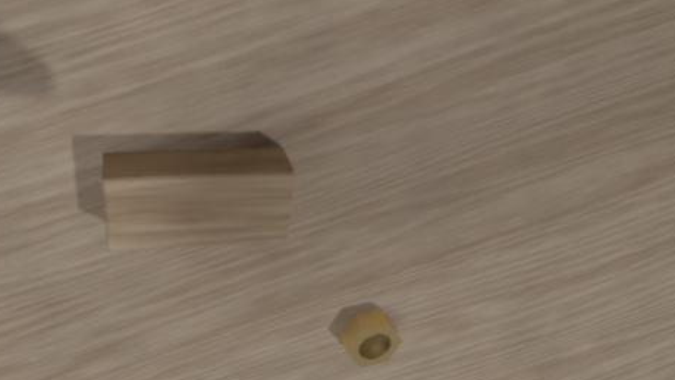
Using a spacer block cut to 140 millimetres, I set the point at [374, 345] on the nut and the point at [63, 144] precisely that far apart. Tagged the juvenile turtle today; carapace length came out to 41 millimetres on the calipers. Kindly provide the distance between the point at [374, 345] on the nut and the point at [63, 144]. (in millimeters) 140 millimetres.
